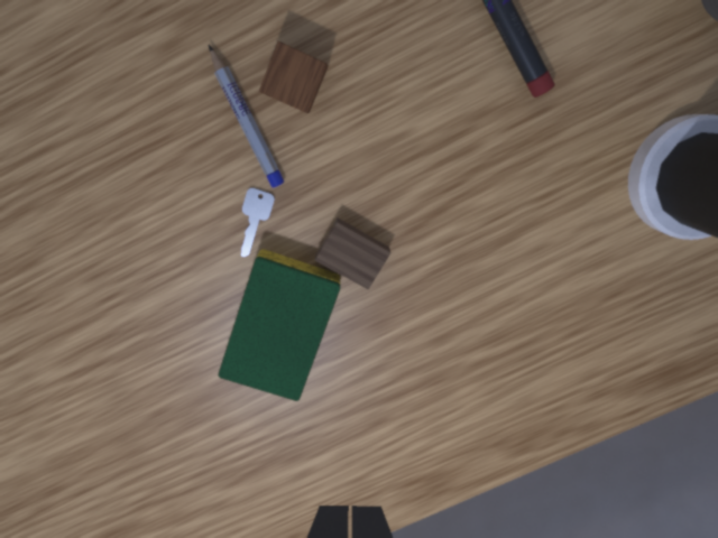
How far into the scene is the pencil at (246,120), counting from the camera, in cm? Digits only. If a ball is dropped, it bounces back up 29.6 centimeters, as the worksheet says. 41.2
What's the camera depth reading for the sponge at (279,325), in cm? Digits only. 43.5
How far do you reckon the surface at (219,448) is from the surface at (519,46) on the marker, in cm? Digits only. 38.9
